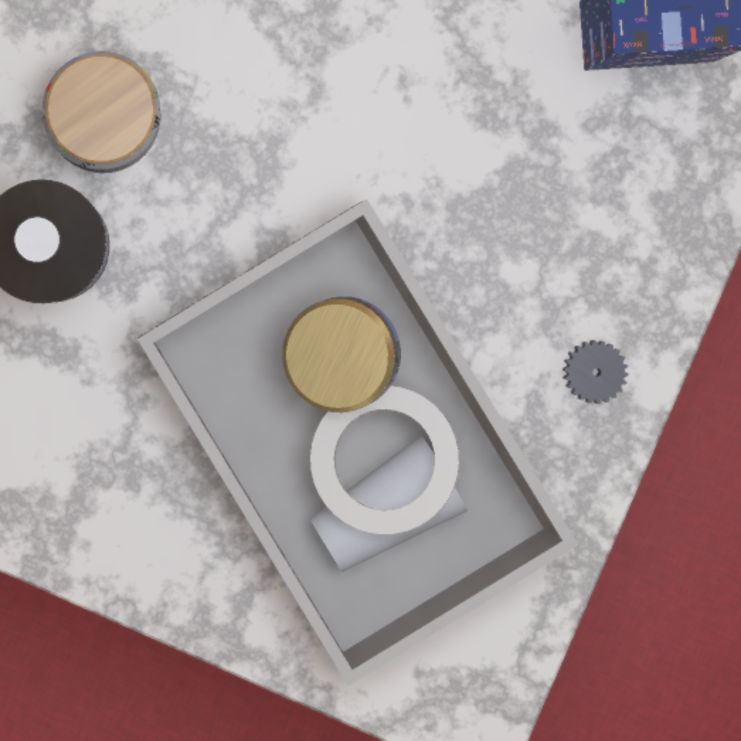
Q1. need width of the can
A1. roughly 9 cm

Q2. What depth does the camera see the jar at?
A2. roughly 233 cm

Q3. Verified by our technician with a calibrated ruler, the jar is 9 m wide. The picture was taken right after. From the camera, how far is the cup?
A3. roughly 236 cm

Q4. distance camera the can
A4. roughly 231 cm

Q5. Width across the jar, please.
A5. That 9 m doesn't fit this picture. I'd estimate 9 cm.

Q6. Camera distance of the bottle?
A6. roughly 212 cm

